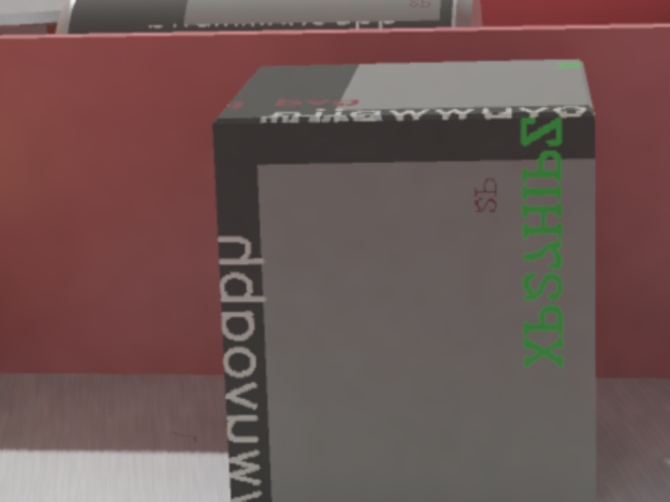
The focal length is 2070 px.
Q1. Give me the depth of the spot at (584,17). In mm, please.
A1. 1017mm

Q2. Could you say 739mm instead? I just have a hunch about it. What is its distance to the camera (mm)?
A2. 1017mm

